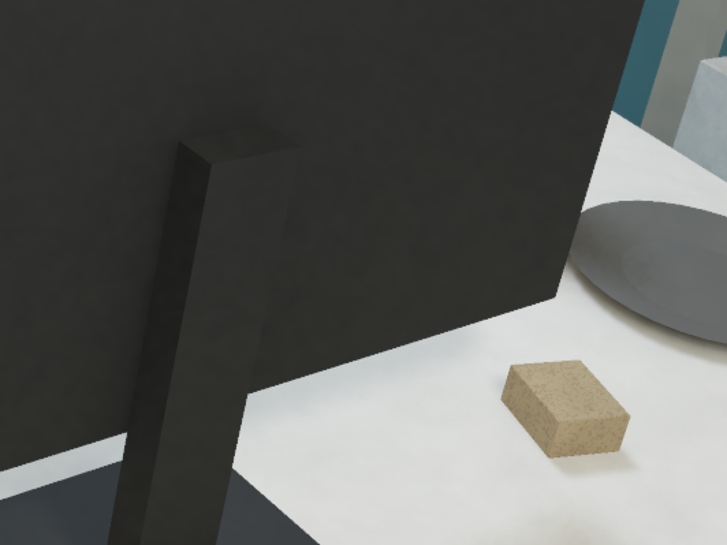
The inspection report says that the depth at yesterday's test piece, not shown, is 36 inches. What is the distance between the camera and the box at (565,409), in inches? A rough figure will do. 47 inches
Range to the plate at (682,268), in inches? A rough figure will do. 58 inches
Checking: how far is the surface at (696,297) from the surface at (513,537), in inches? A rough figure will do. 15 inches
